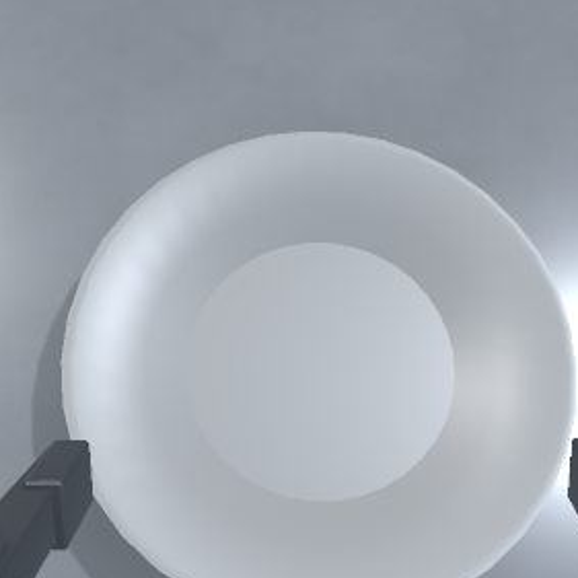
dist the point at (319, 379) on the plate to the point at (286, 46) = 126 millimeters
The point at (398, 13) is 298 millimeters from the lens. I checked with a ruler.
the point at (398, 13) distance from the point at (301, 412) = 158 millimeters
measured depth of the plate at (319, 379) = 235 millimeters
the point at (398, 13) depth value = 298 millimeters
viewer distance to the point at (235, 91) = 281 millimeters
